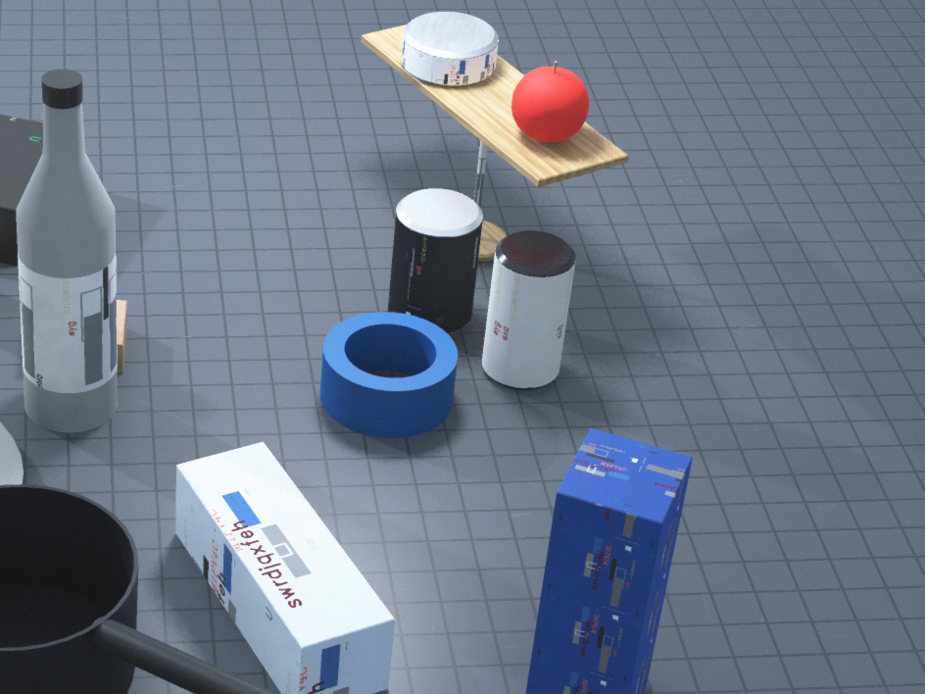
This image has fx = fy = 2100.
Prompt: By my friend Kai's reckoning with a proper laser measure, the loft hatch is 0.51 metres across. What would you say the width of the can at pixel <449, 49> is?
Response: 0.08 metres, roughly.

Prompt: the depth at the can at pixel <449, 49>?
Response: I'd say 1.84 metres.

